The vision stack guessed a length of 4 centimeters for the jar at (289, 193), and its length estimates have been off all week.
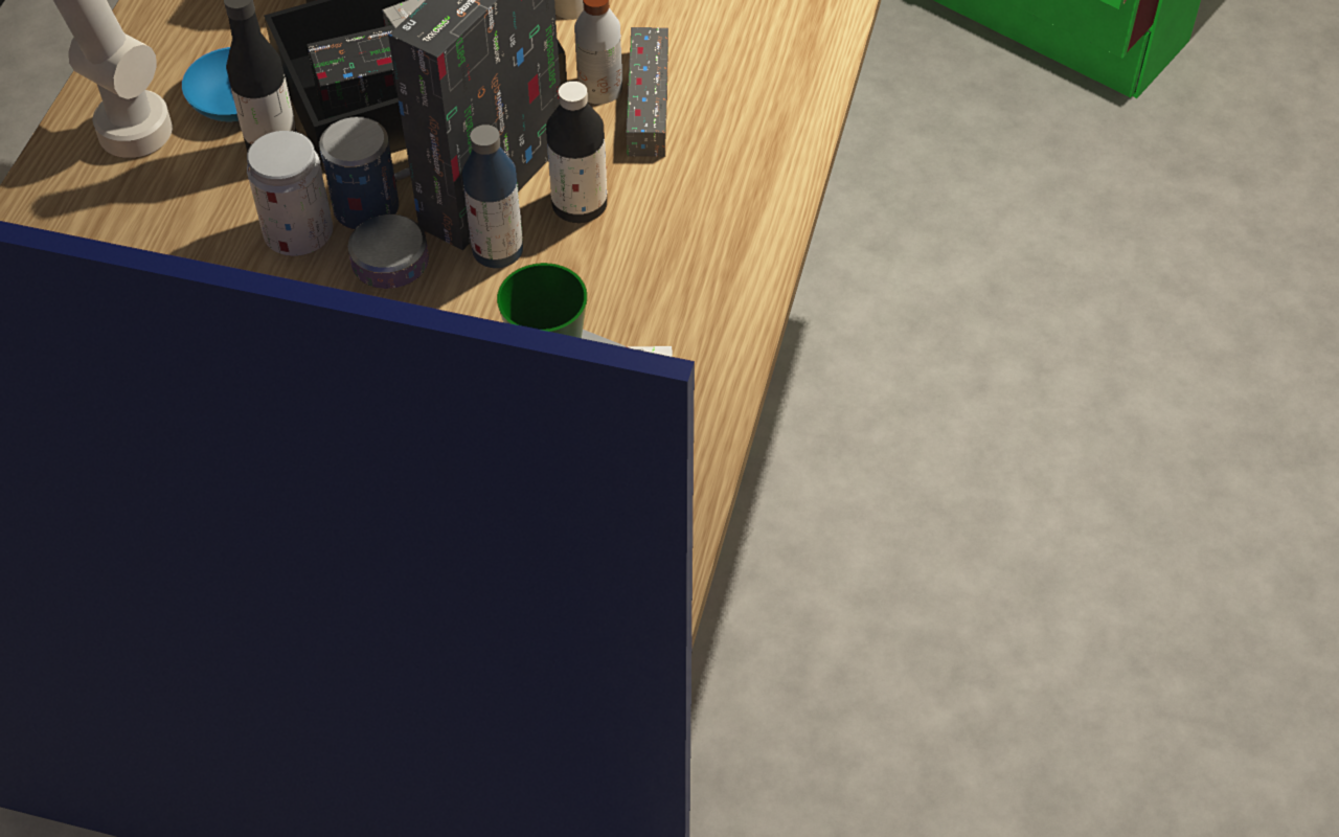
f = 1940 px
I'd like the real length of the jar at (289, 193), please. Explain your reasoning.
Distance from the camera ≈ 209.6 cm
Opposite edges: (274, 131), (304, 253)
Span in pixels = √((304 - 274)² + (253 - 131)²) = 126 px
Real span = distance from the camera · span in pixels / focal length = 209.6 · 126 / 1940 = 13.6 cm
